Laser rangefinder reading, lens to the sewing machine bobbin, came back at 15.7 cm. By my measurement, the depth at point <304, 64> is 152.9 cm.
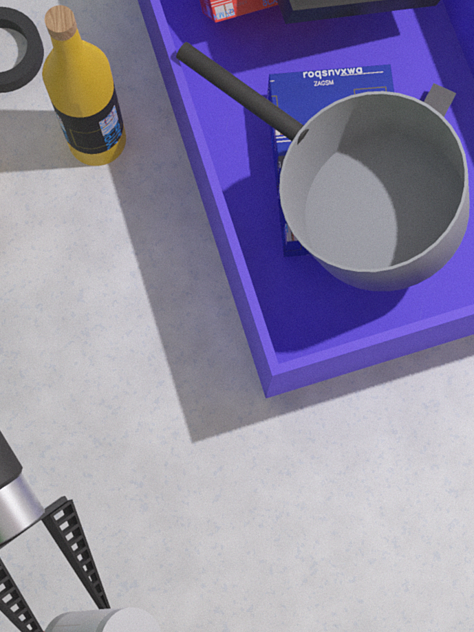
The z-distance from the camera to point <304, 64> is 152.9 cm.
